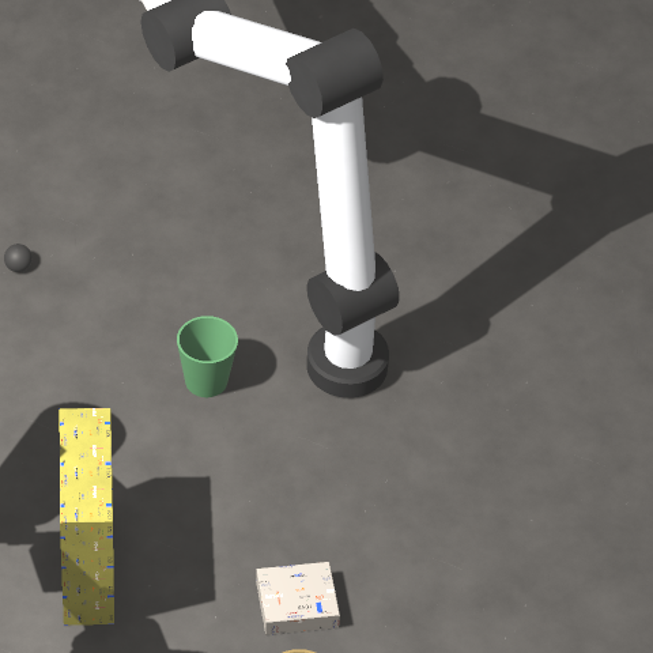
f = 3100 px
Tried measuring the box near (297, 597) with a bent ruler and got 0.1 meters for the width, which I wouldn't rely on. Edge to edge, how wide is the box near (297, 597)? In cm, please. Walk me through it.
Distance ~ 357.0 cm
Edges: (261, 601), (335, 594)
Size in pixels = sqrt((335 - 261)**2 + (601 - 594)**2) = 74 px
Actual size = distance * size in pixels / focal length = 357.0 * 74 / 3100 = 8.5 cm
